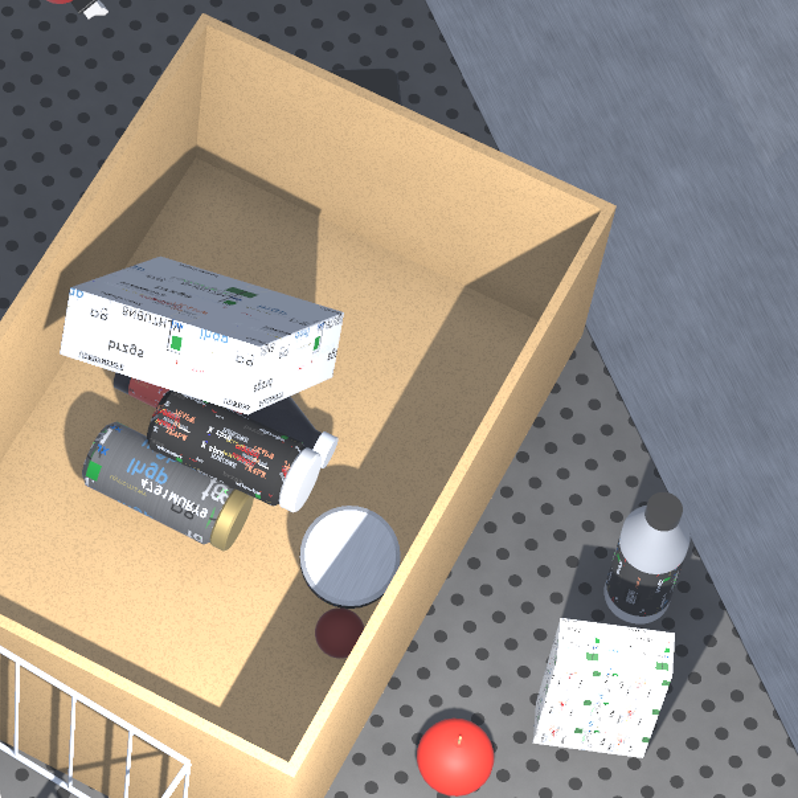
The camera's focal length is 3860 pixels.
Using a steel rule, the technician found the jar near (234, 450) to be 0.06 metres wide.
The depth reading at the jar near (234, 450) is 3.29 metres.
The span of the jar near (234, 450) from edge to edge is 0.06 metres.
